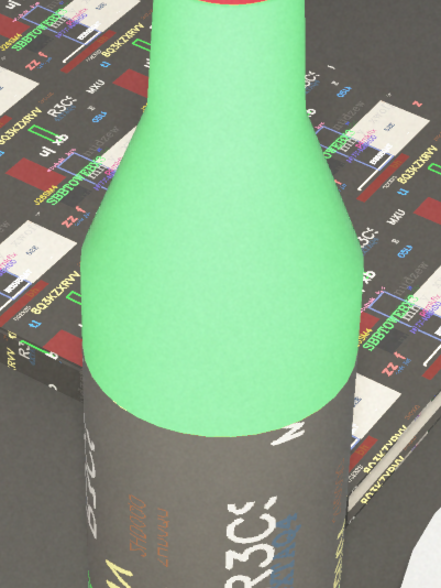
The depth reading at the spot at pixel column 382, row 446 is 0.66 meters.
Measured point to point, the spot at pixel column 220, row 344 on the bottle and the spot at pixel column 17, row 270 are 0.217 meters apart.
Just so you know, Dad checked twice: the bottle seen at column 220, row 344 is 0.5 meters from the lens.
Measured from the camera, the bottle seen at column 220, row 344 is 0.5 meters away.
